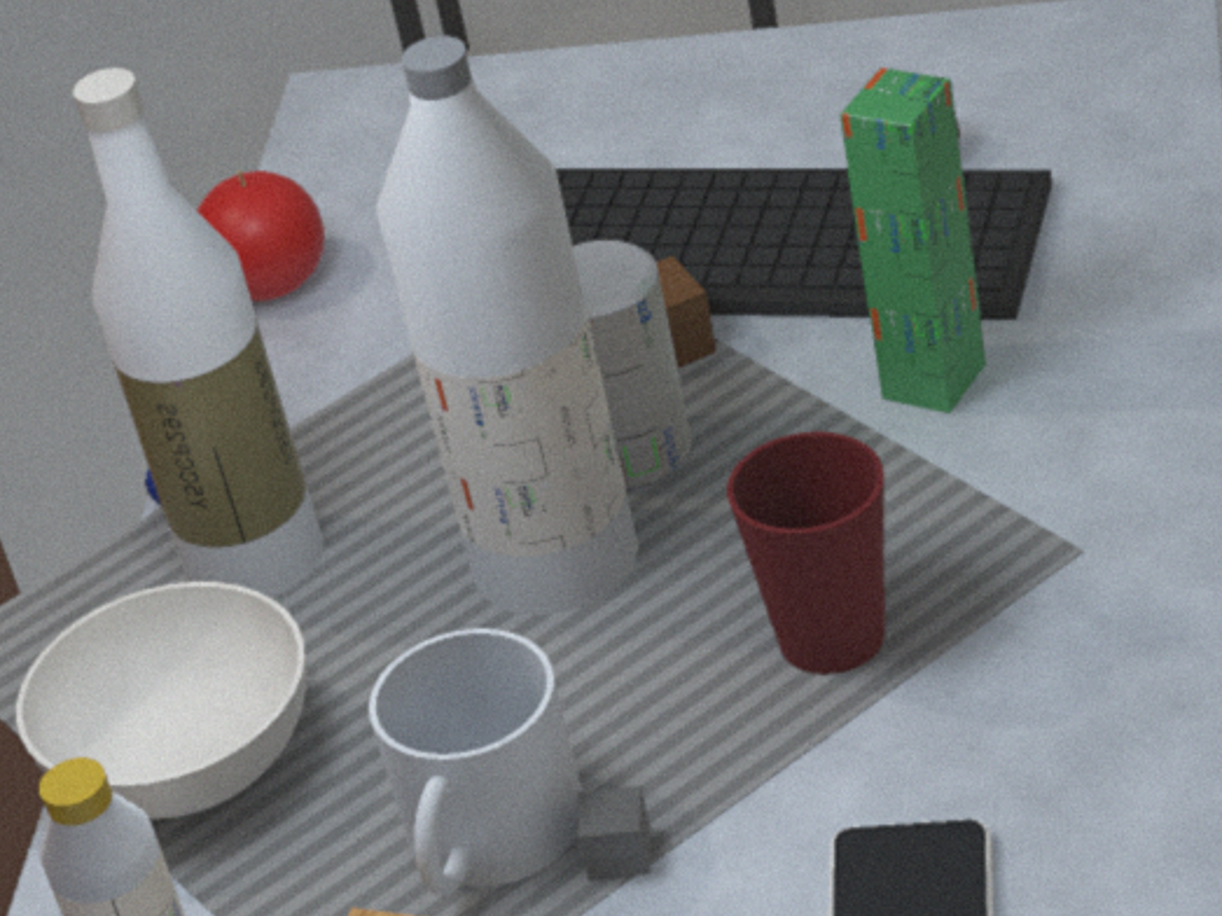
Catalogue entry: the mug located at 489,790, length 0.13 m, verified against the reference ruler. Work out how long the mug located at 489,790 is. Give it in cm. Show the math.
True size = 13.0 cm (from the question)
Answer: 13.0 cm
